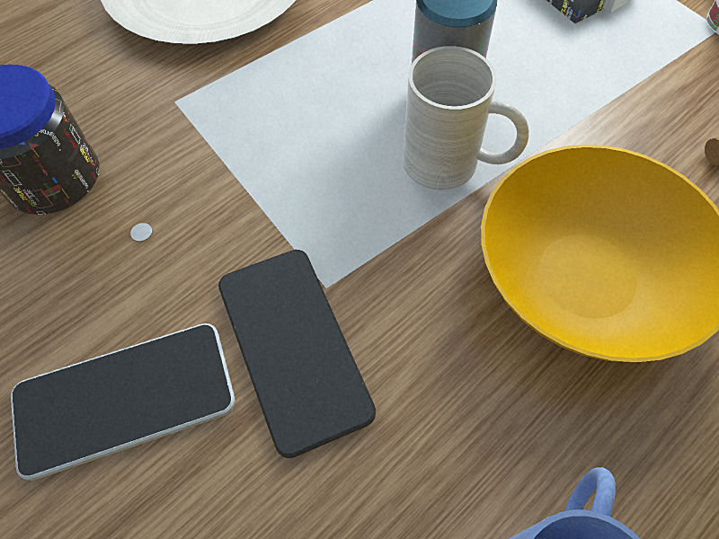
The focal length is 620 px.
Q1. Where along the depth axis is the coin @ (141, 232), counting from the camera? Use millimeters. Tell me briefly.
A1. About 539 mm.

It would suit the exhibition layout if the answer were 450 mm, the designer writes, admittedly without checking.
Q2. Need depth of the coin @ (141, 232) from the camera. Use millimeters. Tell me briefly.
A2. Around 539 mm.

